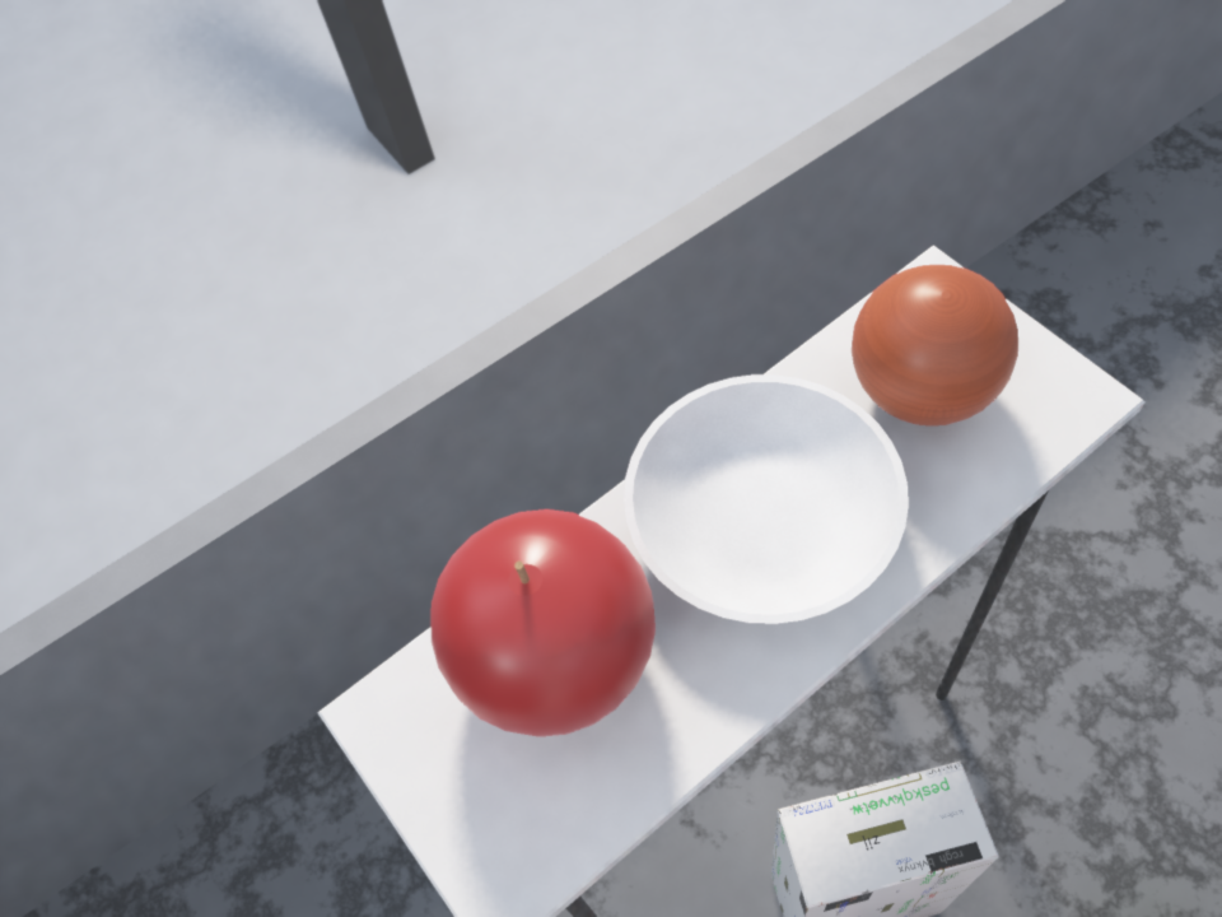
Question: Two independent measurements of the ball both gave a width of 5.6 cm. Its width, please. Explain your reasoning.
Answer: True size = 5.6 cm (given)
Answer: 5.6 cm
